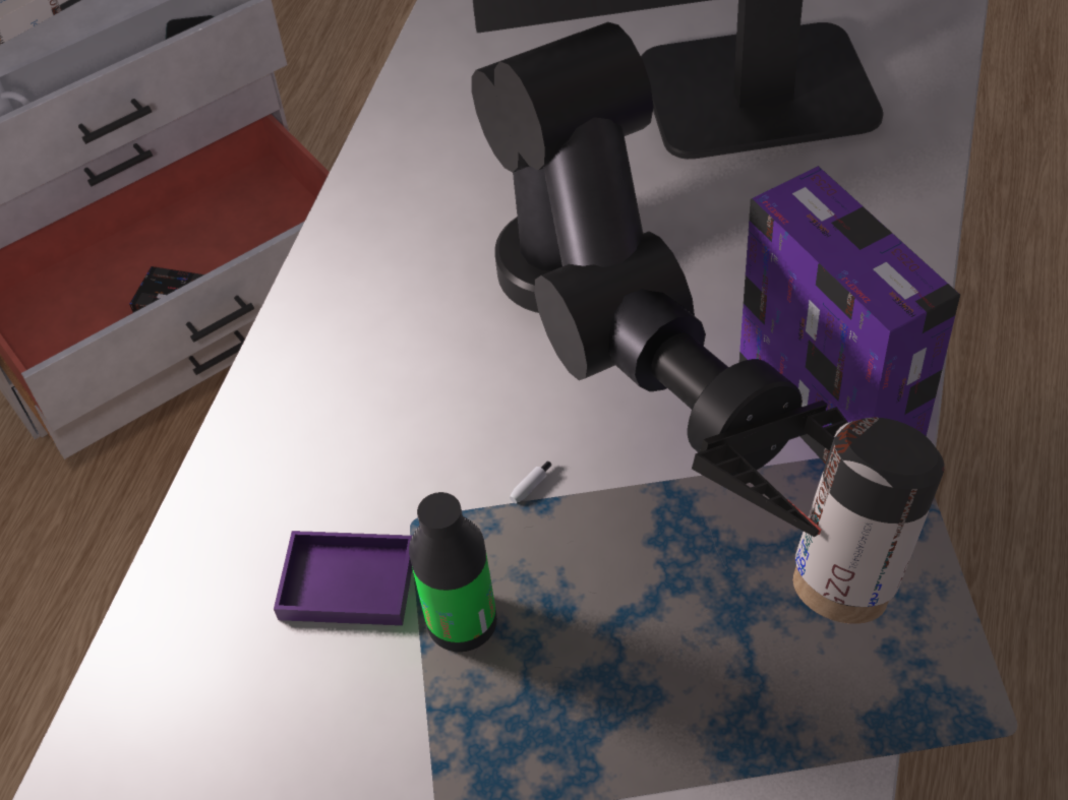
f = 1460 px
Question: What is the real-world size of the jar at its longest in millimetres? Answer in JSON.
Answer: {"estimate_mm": 135}

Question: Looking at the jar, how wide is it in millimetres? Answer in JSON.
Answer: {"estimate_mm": 68}

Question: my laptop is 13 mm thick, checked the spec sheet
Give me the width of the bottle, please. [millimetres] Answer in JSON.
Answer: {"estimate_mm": 51}

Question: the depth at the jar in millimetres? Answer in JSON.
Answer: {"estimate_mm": 894}

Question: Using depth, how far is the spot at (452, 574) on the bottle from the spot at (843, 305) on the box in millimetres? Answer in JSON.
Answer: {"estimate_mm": 336}

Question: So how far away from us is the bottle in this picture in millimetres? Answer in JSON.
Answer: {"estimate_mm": 1004}

